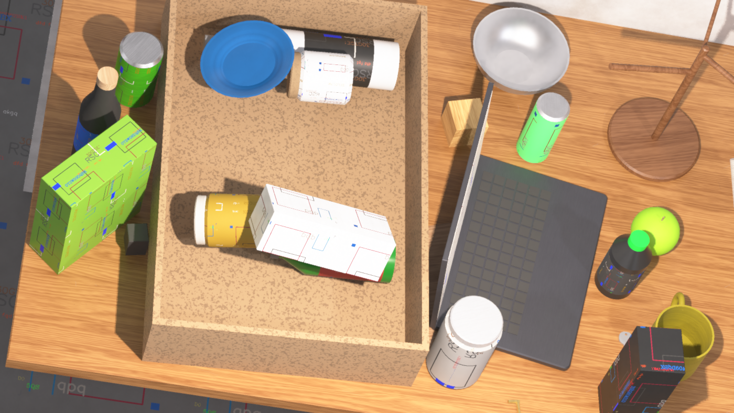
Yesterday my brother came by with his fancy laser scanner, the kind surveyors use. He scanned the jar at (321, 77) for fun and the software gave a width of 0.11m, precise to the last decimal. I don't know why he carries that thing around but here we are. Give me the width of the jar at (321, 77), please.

0.11m

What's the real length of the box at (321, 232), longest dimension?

0.23m

